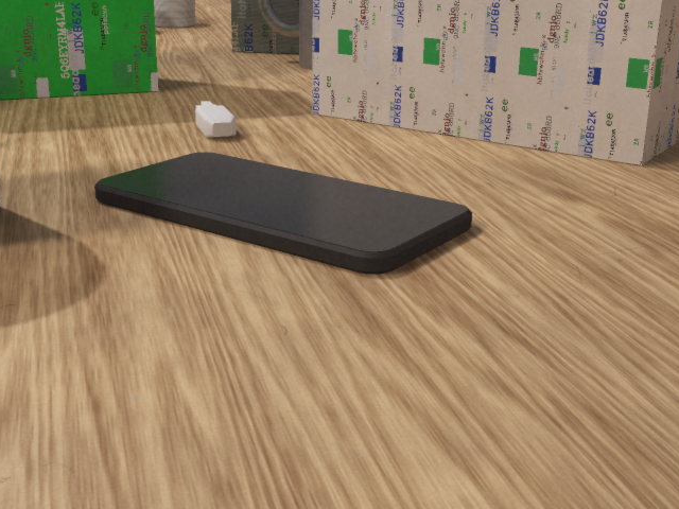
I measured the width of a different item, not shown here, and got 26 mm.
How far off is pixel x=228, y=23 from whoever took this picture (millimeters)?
976 mm.
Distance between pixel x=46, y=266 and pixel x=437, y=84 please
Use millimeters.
261 mm.
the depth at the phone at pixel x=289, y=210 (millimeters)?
383 mm.
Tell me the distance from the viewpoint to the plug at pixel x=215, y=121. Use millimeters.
519 mm.
